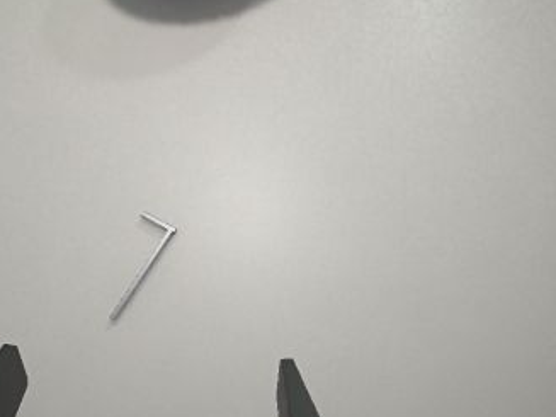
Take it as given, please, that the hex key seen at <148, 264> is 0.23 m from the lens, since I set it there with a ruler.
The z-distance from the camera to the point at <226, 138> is 0.266 m.
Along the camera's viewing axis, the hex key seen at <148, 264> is 0.23 m out.
